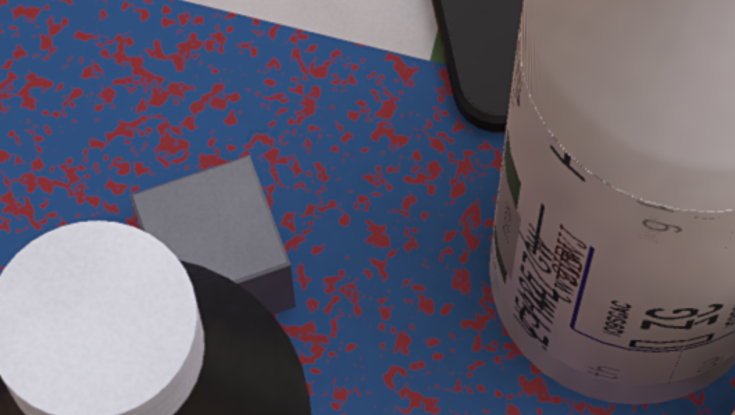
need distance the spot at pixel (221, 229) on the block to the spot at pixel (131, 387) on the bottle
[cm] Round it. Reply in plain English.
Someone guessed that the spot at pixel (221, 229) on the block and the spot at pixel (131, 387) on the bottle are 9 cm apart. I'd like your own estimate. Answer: As the crow flies, the spot at pixel (221, 229) on the block to the spot at pixel (131, 387) on the bottle is 16 cm.
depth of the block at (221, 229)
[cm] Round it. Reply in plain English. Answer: The scene depth at the block at (221, 229) is 44 cm.
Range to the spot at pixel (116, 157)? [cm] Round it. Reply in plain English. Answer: The spot at pixel (116, 157) is at a depth of 48 cm.
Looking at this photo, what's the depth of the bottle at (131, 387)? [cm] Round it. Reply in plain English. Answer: The distance from the camera to the bottle at (131, 387) is 28 cm.
